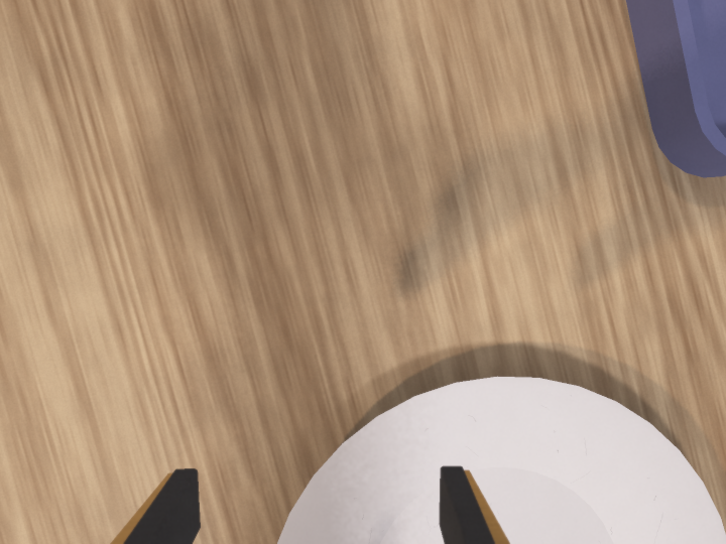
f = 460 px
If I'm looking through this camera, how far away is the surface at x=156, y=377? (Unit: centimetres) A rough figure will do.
20
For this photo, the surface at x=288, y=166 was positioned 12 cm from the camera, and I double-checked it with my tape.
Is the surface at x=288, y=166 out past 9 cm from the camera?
Yes.
